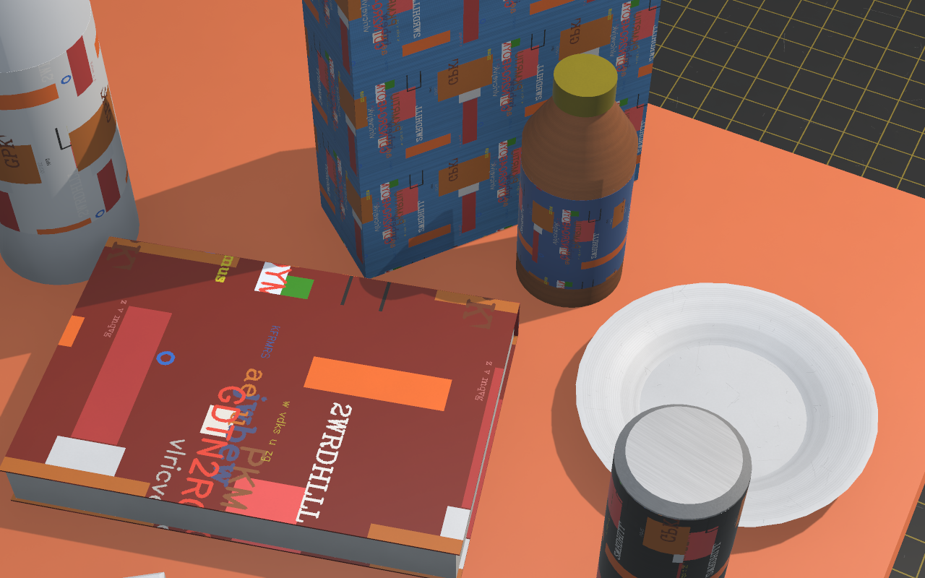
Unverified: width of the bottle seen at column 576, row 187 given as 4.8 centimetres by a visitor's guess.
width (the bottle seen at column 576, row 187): 5.6 centimetres.
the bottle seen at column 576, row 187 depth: 75 centimetres.
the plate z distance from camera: 78.5 centimetres.
